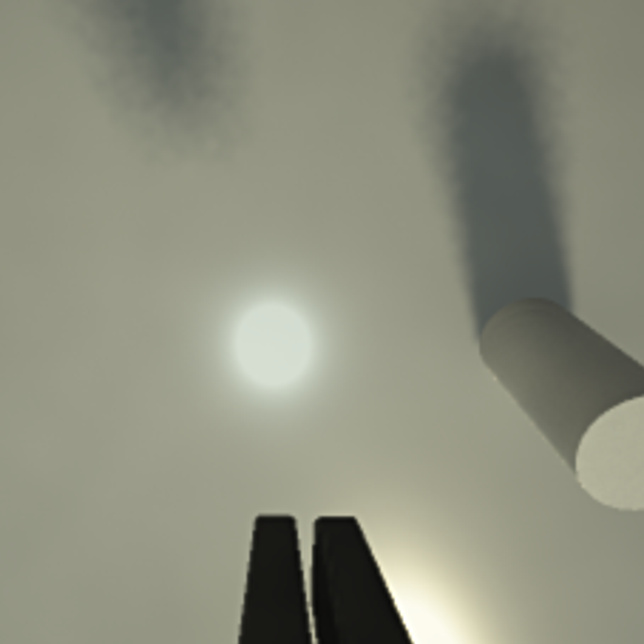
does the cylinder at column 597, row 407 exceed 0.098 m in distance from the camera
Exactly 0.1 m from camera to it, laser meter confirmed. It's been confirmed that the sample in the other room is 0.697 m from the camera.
Yes

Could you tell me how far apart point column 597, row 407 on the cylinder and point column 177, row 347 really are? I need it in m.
0.077

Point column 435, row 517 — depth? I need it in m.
0.154

